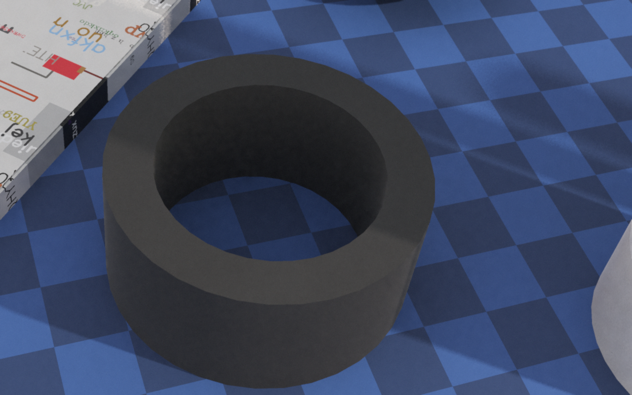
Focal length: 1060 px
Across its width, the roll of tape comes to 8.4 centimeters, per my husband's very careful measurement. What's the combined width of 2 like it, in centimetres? 16.8 centimeters
